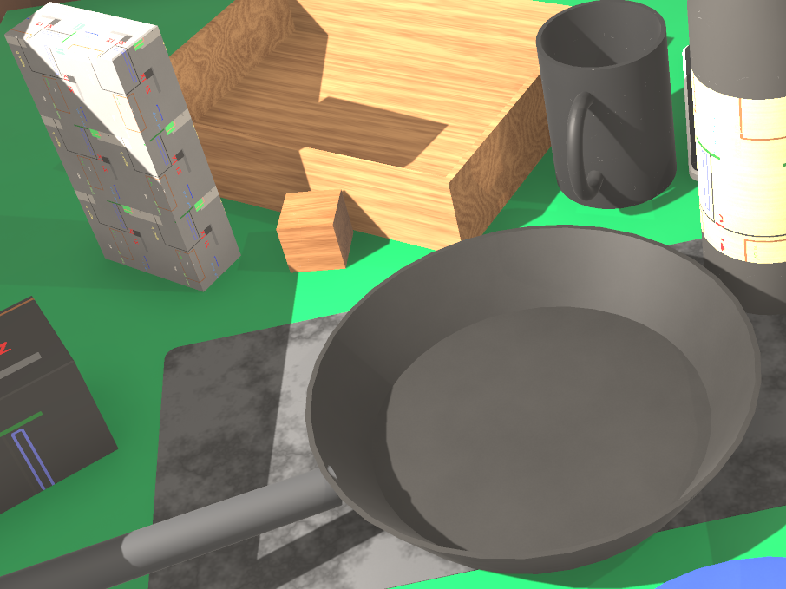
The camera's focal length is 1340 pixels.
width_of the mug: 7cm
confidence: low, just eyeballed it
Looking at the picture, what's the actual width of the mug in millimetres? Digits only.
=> 78
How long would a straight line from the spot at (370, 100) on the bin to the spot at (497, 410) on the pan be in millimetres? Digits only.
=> 343
